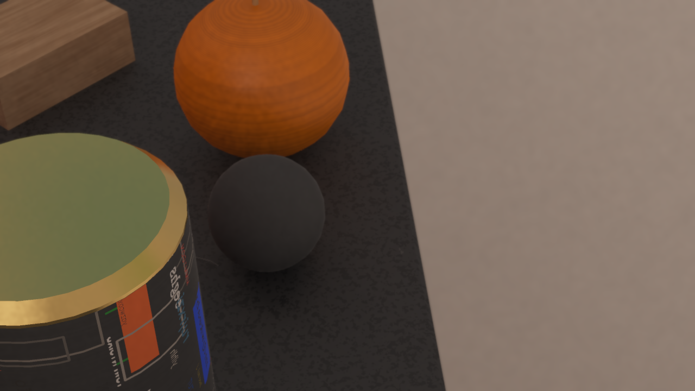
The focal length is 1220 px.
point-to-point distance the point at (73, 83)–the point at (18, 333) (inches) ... 10.7
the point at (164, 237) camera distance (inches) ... 11.9
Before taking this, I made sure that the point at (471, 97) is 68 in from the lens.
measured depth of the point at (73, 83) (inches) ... 21.5
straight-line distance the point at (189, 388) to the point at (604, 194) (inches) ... 50.3
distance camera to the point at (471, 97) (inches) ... 68
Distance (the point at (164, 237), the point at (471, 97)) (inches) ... 57
